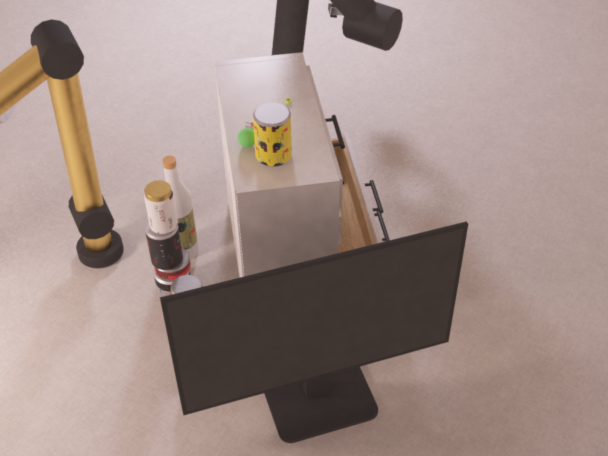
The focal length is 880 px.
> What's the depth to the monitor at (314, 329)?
The camera sees the monitor at (314, 329) at a depth of 1.72 meters.
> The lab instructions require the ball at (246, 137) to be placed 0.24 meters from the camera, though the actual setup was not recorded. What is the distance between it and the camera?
Measured from the camera, the ball at (246, 137) is 1.79 meters away.
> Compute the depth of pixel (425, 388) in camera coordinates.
The camera is separated from pixel (425, 388) by 1.92 meters.
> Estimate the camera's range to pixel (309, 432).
The depth at pixel (309, 432) is 1.84 meters.
